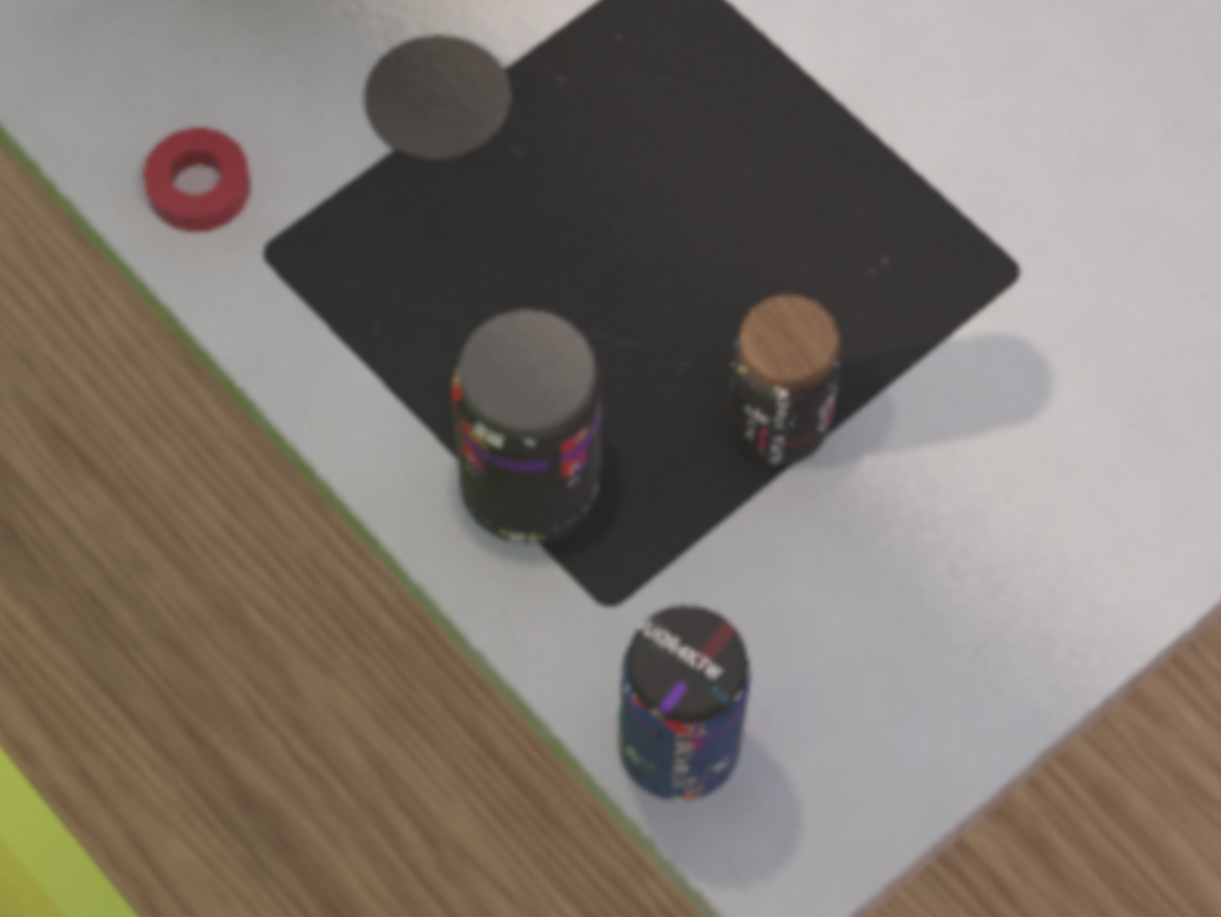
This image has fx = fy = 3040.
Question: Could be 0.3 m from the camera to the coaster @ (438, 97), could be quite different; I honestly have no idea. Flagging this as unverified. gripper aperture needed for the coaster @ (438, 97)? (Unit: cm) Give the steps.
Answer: Distance from the camera: about 191.8 cm
Opposite edges: (364, 97), (509, 97)
Apparent size = 509 - 364 = 145 px
Physical size = distance from the camera * apparent size / focal length = 191.8 * 145 / 3040 = 9.1 cm
